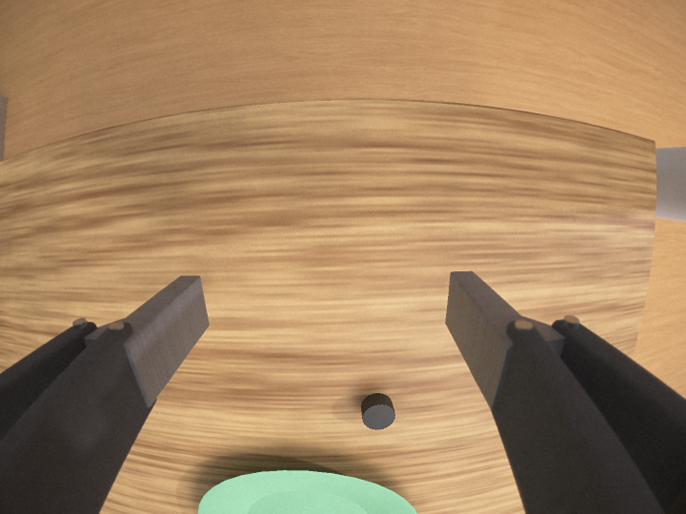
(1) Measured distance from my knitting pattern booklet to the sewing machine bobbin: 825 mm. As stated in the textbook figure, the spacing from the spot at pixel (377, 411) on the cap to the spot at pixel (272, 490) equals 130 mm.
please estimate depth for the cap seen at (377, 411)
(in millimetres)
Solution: The camera is 213 mm from the cap seen at (377, 411).
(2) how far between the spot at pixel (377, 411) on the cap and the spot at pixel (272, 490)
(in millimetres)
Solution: 130 mm
